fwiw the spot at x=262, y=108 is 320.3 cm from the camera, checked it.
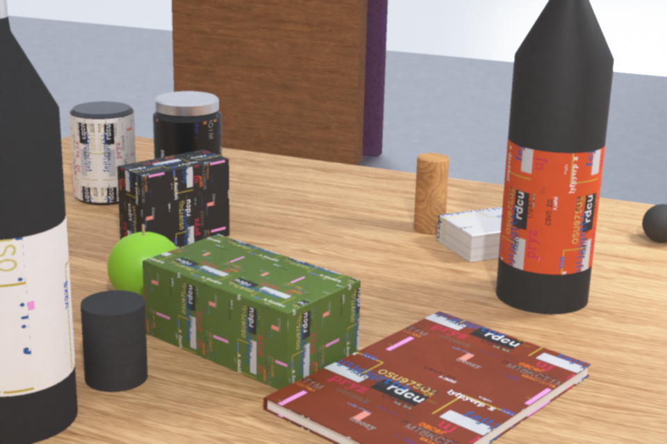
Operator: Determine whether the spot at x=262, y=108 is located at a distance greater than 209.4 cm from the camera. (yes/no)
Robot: Yes
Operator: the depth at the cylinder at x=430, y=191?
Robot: 100.6 cm
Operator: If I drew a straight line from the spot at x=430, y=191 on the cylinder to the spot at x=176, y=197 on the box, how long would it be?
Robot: 23.5 cm
